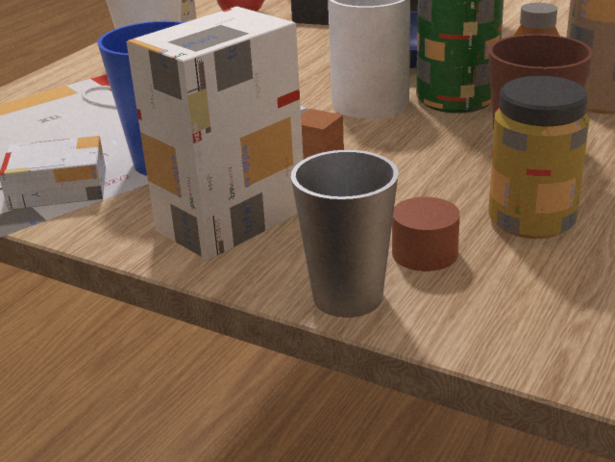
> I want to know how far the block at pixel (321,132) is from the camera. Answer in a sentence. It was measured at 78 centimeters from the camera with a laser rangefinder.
The depth is 78 centimeters.
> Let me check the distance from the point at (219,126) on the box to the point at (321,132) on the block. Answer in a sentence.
It comes to 16.9 centimeters.
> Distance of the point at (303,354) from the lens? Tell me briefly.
60.3 centimeters from the camera.
